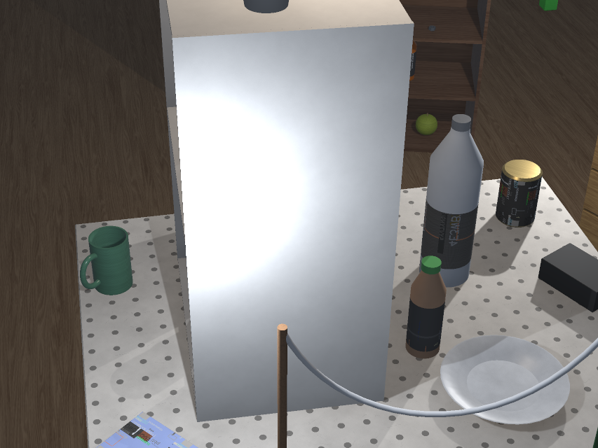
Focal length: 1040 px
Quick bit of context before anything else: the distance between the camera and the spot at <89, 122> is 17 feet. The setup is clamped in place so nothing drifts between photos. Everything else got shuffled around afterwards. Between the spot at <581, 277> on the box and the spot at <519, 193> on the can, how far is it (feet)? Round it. About 1 foot.
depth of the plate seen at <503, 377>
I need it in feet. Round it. About 7 feet.
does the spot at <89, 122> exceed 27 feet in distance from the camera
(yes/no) No.
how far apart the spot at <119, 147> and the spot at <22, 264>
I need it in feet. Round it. About 3 feet.
